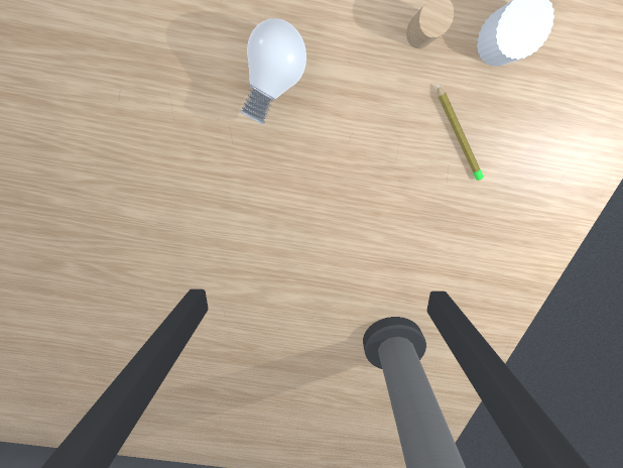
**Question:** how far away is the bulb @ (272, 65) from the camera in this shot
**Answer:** That's 216mm.

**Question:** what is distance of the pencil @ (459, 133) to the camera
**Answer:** The depth is 271mm.

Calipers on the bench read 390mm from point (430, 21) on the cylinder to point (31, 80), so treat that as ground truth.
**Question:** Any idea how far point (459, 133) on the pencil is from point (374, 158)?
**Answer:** It comes to 89mm.

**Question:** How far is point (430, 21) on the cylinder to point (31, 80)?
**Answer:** Straight line: 390mm.

